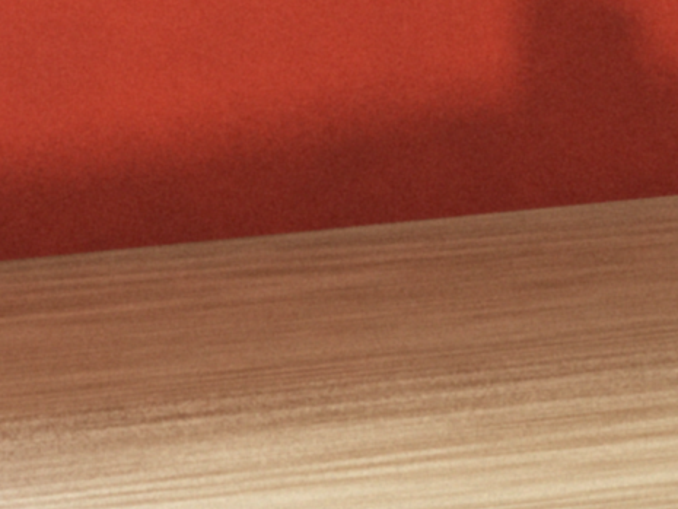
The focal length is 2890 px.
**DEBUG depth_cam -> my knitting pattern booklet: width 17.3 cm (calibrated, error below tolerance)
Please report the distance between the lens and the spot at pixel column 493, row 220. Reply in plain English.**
It's about 117.8 cm away.

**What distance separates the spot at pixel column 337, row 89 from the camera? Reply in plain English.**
The spot at pixel column 337, row 89 sits about 115.5 cm away.

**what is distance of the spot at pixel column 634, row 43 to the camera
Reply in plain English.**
Roughly 117.3 cm.

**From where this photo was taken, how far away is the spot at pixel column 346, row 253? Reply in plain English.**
114.8 cm or so.

